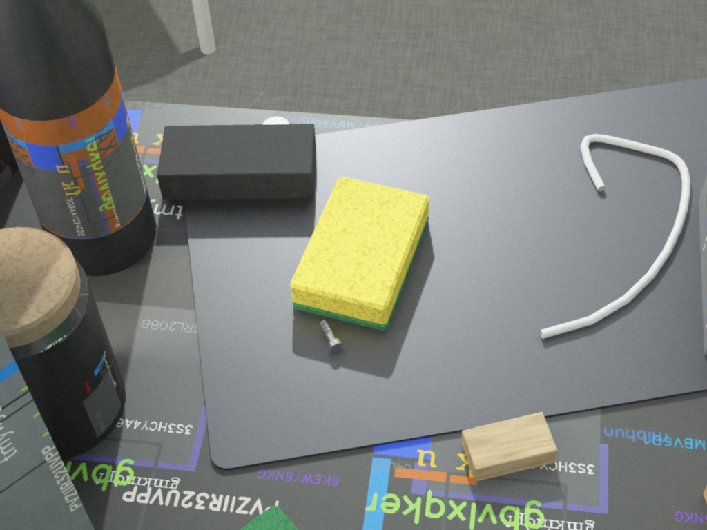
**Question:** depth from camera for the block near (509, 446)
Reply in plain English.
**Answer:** Approximately 0.714 m.

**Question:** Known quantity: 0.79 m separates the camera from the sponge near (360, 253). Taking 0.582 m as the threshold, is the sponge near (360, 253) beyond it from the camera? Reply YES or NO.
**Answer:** YES

